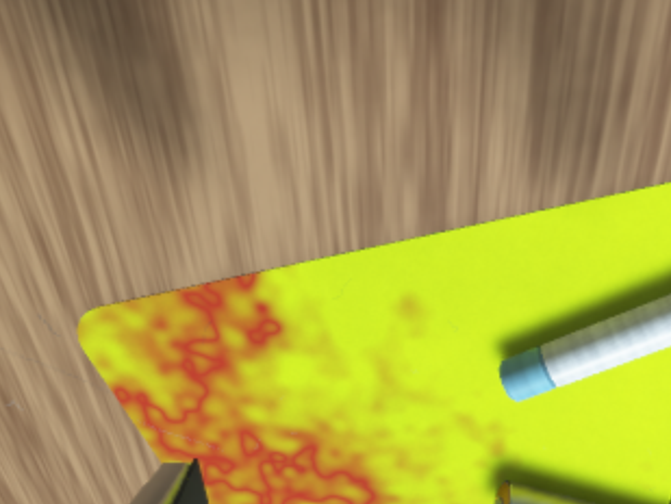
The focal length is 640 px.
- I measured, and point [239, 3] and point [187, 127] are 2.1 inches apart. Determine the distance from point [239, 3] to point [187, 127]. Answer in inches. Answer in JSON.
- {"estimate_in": 2.1}
